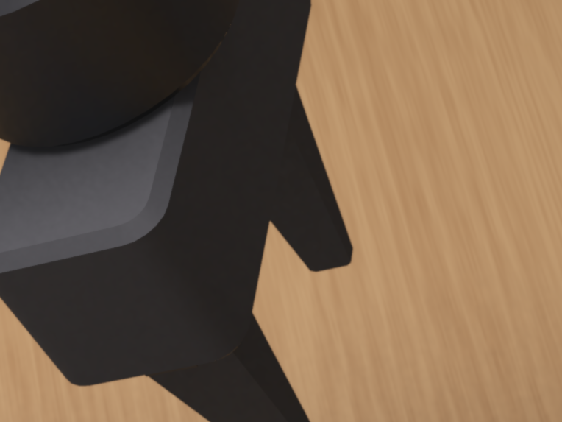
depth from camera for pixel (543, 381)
About 0.743 m.
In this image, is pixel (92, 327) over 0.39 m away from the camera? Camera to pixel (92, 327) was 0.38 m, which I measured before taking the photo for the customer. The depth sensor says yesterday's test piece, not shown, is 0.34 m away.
No.
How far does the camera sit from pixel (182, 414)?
About 0.721 m.
